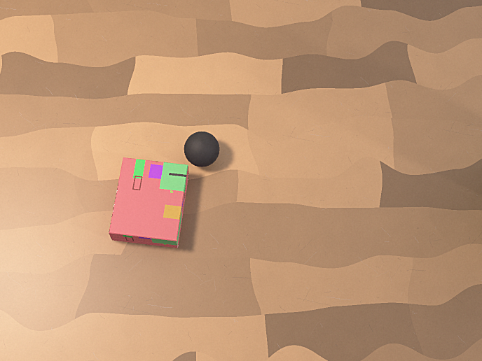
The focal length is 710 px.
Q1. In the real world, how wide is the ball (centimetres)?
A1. 4 cm

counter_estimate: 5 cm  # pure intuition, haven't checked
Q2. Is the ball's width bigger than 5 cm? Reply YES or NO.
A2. NO

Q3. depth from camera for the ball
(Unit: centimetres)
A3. 78 cm

